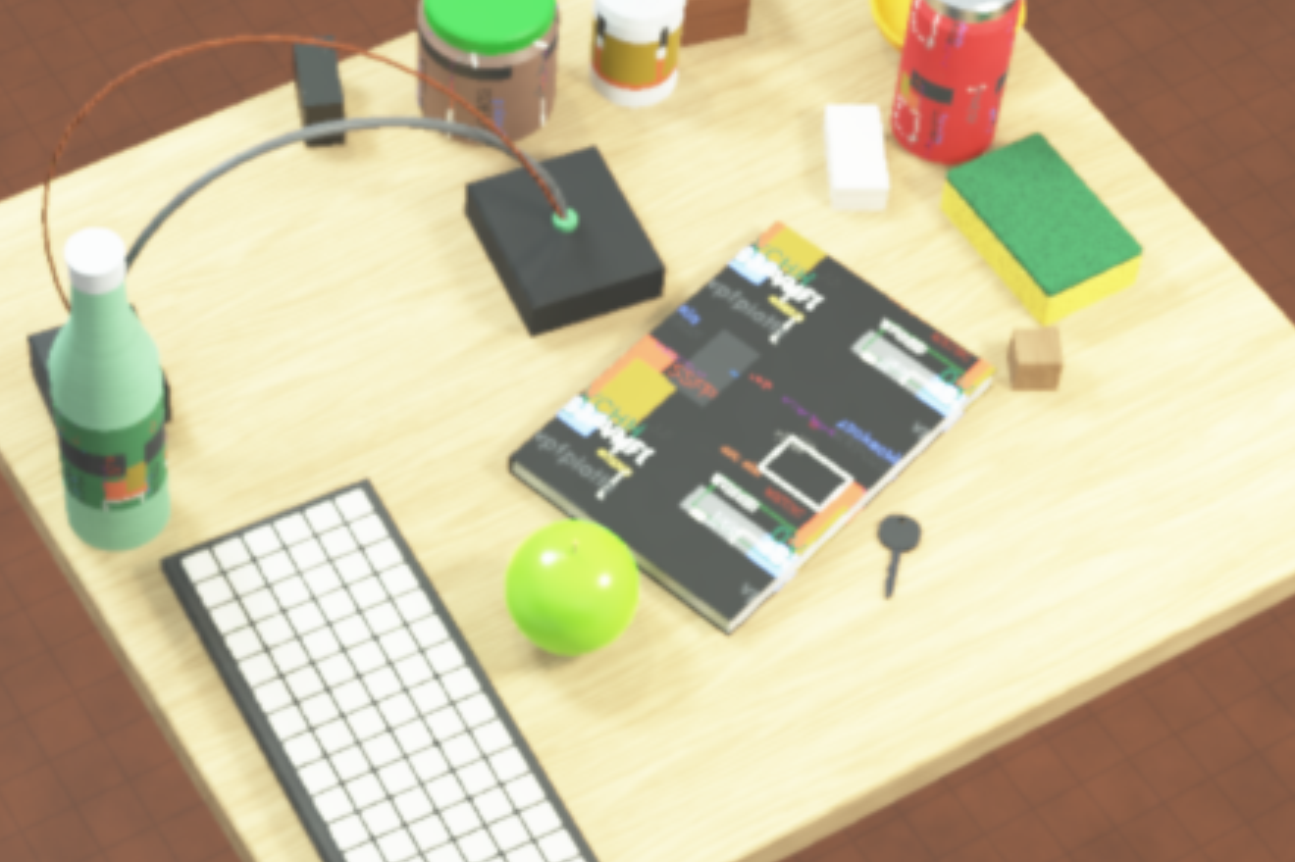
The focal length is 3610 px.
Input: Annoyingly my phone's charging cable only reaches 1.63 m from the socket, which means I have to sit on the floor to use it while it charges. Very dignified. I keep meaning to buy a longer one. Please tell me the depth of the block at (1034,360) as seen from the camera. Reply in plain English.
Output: It's about 2.11 m away.
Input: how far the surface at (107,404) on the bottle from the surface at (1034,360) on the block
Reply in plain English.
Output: My estimate is 0.55 m.
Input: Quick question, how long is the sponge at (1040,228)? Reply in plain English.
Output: Somewhere around 0.12 m.
